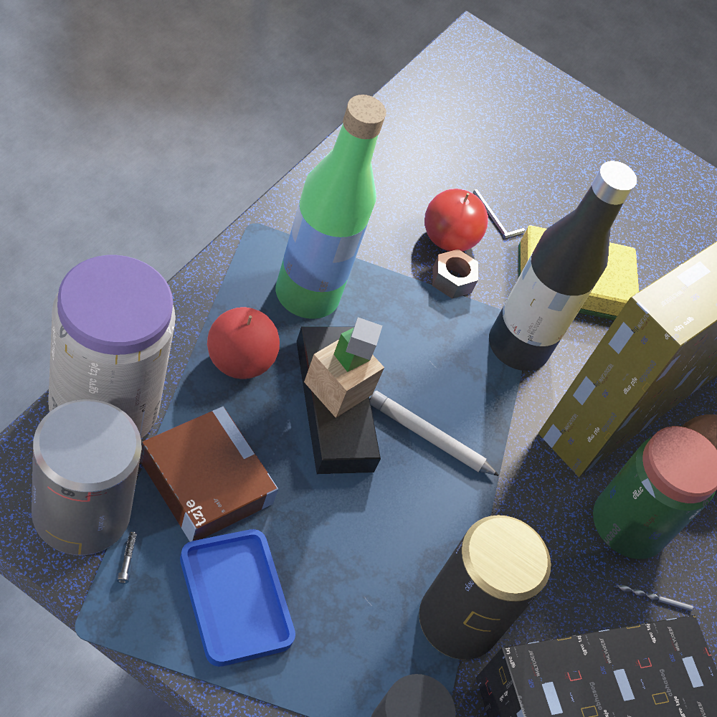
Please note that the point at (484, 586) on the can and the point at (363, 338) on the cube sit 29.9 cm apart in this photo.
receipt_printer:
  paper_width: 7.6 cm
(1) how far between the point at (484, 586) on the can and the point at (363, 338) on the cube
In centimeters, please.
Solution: Based on your figure, 29.9 cm.
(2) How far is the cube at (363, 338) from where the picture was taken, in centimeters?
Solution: 130.1 cm.
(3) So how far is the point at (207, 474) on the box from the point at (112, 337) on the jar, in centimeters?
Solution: It comes to 20.8 cm.
